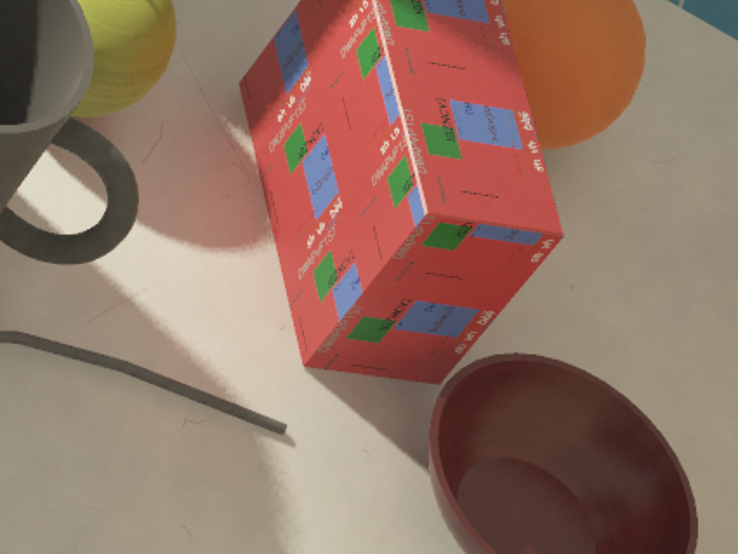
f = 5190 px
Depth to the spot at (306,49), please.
5.8 ft
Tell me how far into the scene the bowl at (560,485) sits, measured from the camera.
5.7 ft
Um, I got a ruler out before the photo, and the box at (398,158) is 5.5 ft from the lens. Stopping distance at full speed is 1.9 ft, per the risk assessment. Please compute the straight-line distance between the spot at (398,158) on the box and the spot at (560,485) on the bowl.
0.4 ft
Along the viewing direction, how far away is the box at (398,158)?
5.5 ft
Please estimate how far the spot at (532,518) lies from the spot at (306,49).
0.6 ft
